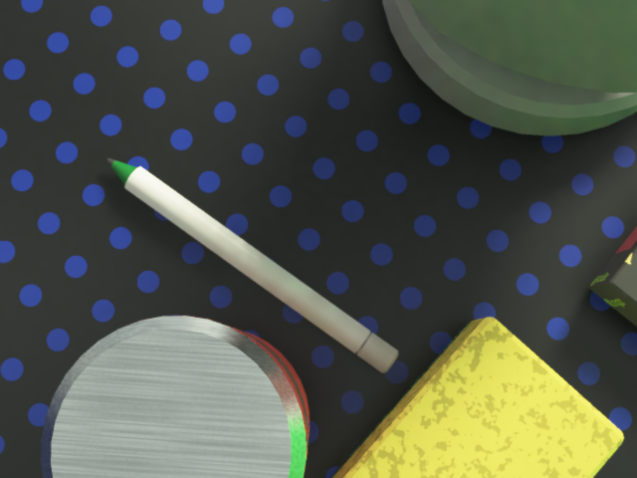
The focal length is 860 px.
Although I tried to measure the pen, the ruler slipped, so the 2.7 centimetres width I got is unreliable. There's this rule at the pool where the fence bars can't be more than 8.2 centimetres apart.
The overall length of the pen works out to 14.2 centimetres.
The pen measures 1.1 centimetres across.
